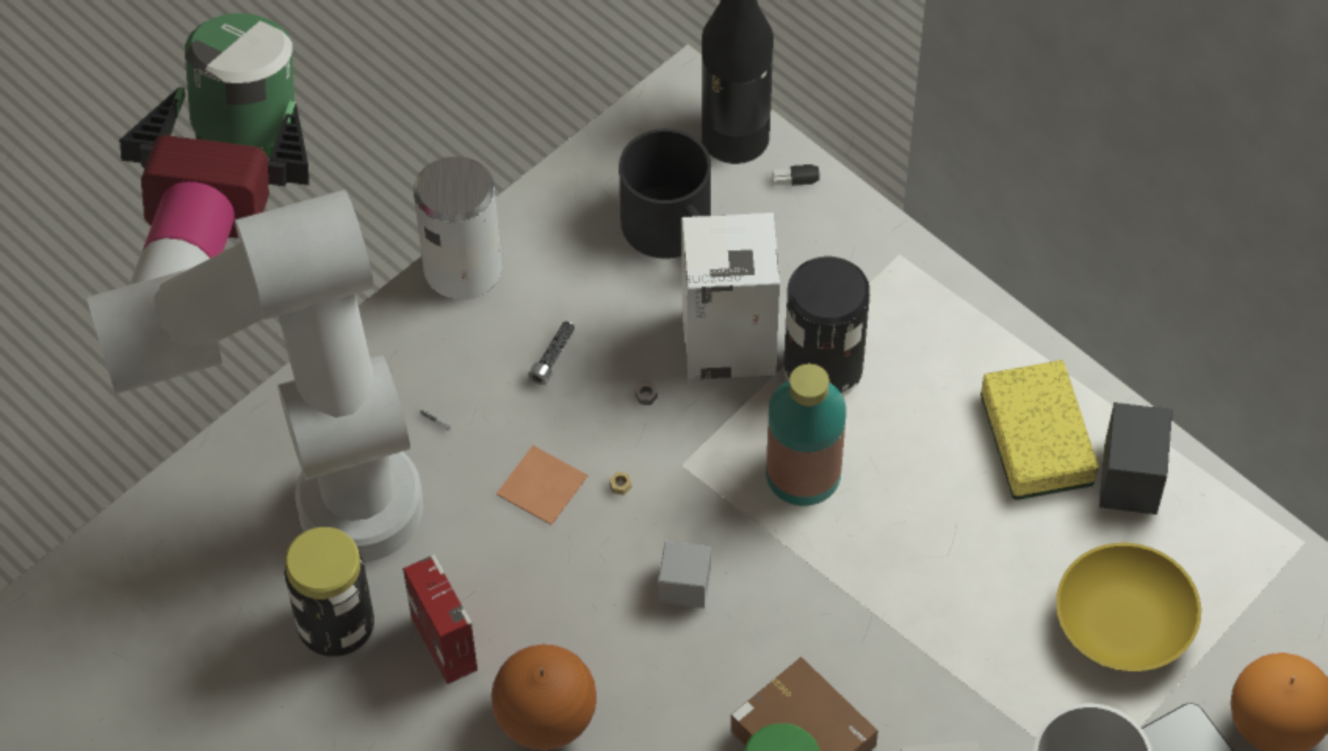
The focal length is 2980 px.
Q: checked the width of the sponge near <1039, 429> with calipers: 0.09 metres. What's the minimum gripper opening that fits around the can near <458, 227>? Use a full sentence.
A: Edge to edge, the can near <458, 227> spans 0.08 metres.
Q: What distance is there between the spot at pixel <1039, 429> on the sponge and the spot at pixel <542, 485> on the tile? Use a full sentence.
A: The vector from the spot at pixel <1039, 429> on the sponge to the spot at pixel <542, 485> on the tile has a length of 0.5 metres.
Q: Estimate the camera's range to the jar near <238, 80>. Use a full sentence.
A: Measured from the camera, the jar near <238, 80> is 2.95 metres away.
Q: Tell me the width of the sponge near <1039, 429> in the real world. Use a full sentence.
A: Measured across, the sponge near <1039, 429> comes to 0.09 metres.
